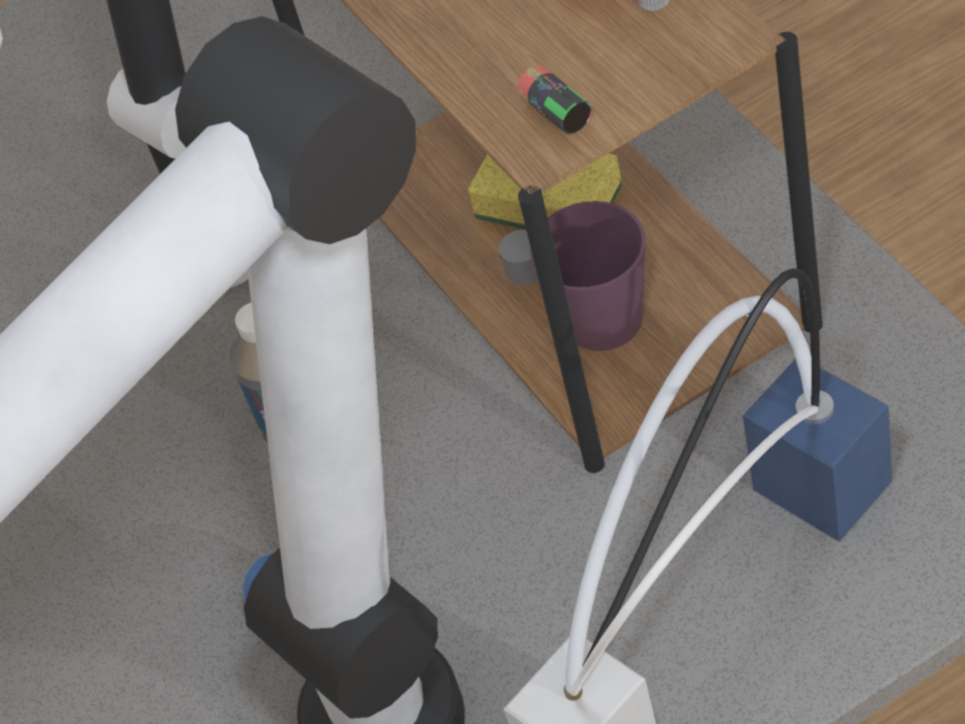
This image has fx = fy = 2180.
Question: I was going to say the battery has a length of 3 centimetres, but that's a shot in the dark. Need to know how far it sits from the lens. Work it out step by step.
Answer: Real size ≈ 5.6 cm
Edge pixels: (523, 73), (584, 124)
Size in pixels = √((584 − 523)² + (124 − 73)²) = 80 px
Depth = focal length × real size ÷ size in pixels = 2180 × 5.6 ÷ 80 = 152.6 cm
